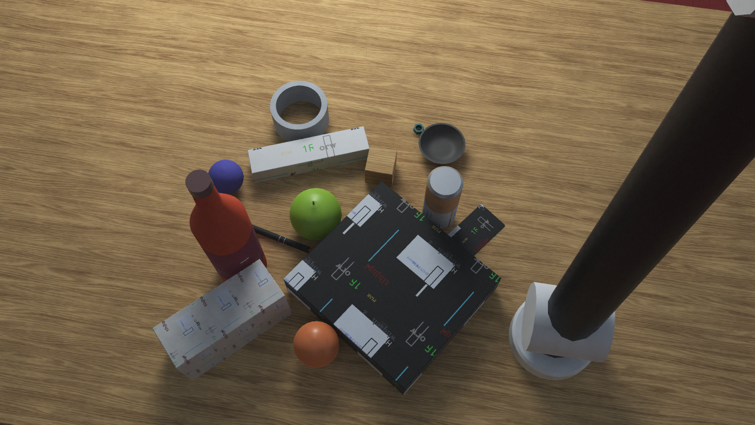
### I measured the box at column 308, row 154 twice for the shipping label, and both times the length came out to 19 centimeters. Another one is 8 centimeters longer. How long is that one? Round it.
27 centimeters.

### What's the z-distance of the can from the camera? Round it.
98 centimeters.

